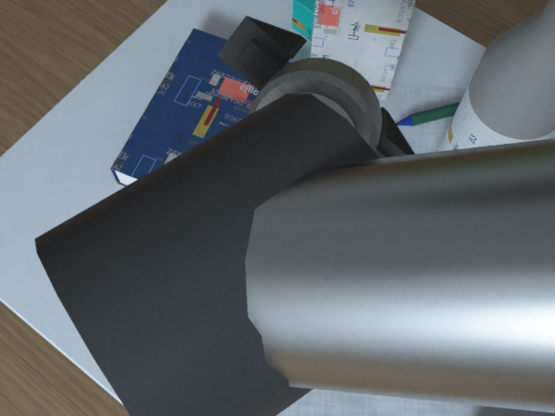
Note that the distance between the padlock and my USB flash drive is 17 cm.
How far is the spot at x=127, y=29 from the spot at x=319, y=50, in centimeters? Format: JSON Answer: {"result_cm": 111.4}
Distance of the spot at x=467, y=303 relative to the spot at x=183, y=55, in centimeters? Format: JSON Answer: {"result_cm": 57.5}
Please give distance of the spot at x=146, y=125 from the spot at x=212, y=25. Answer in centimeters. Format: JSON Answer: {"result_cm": 16.1}
